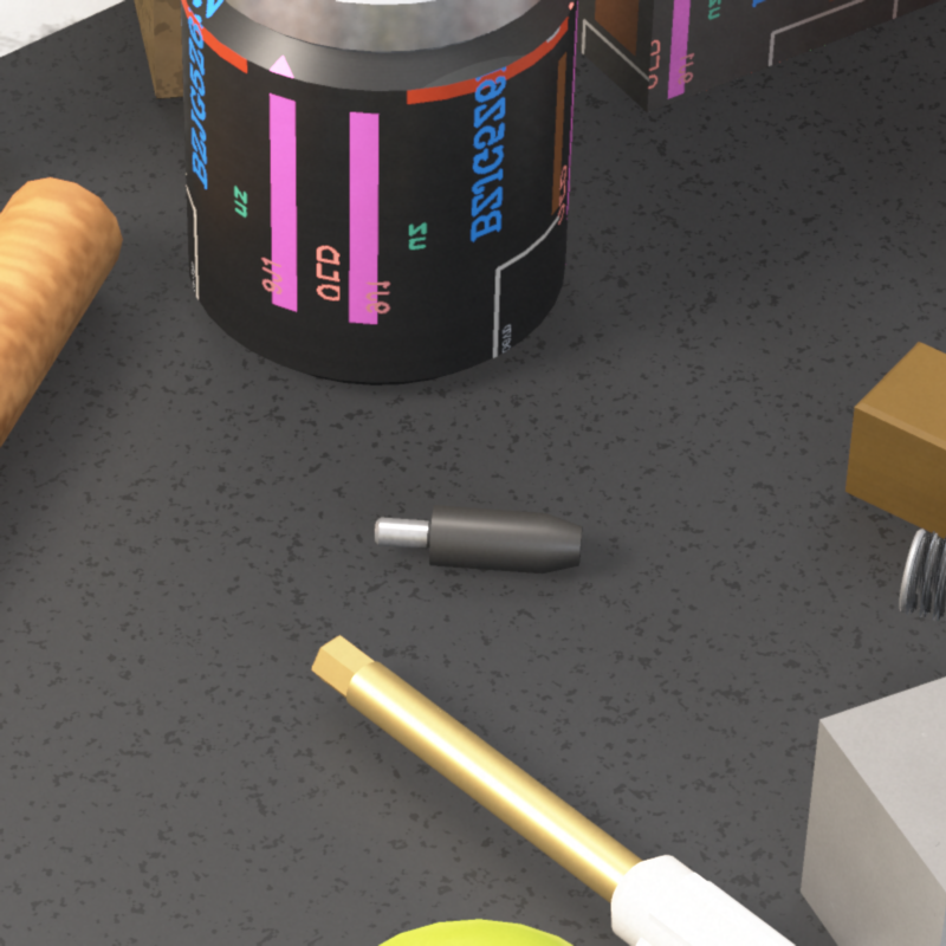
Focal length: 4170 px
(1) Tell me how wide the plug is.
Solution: 11 mm.
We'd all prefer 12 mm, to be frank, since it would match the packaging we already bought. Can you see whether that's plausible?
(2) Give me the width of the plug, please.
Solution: 11 mm.
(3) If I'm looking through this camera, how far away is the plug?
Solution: 805 mm.
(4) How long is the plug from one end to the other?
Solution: 40 mm.
